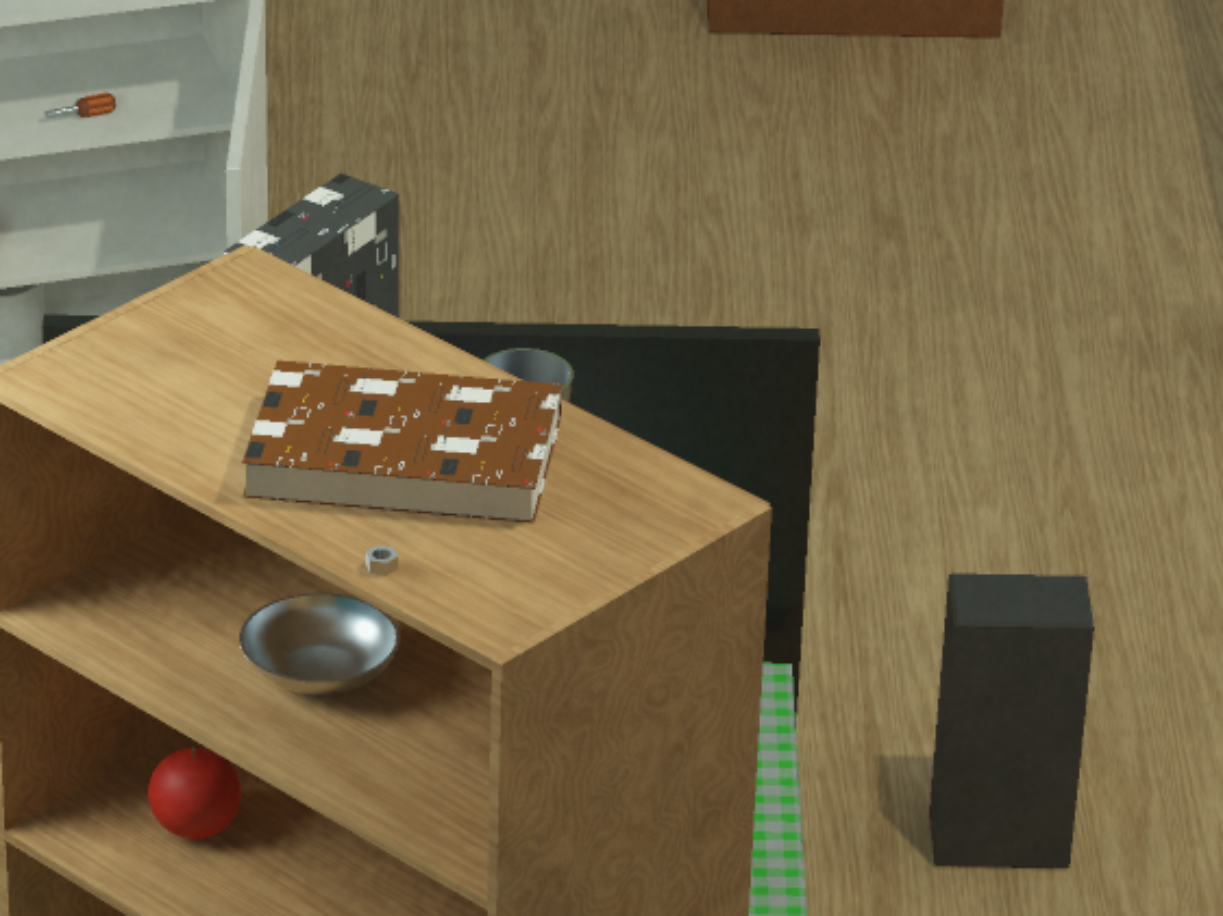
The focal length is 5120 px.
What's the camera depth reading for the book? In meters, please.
3.5
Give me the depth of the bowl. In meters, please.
3.69
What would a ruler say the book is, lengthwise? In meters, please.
0.2
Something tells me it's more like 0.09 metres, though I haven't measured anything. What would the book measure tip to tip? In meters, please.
0.2
